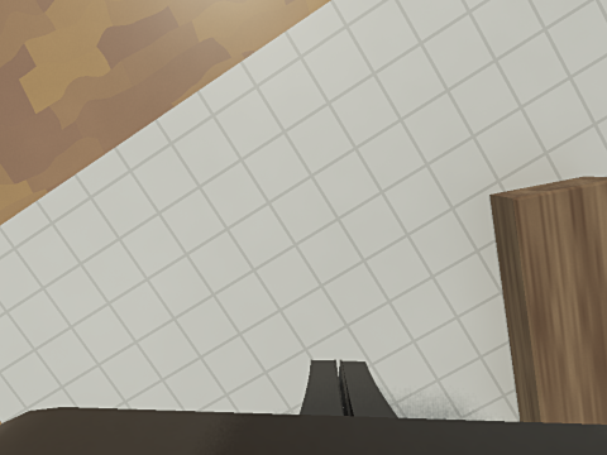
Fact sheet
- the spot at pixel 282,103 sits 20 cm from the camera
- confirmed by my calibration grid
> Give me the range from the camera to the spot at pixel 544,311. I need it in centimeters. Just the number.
18.7
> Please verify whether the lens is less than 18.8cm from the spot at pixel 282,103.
no
